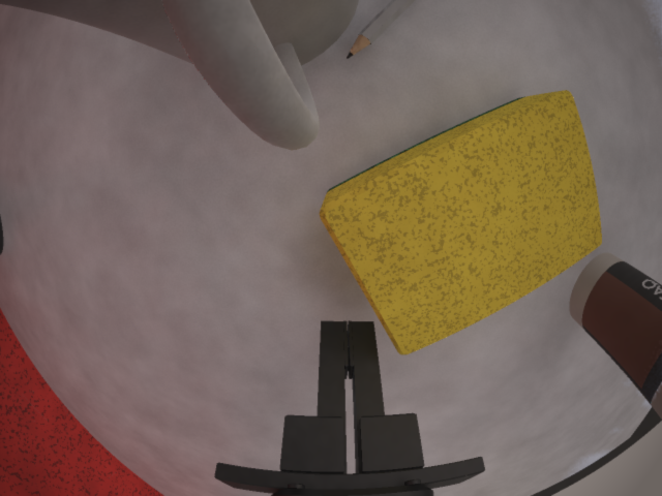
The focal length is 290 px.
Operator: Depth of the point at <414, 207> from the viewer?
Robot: 85 mm
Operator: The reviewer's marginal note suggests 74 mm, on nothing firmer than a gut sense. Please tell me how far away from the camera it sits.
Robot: 85 mm
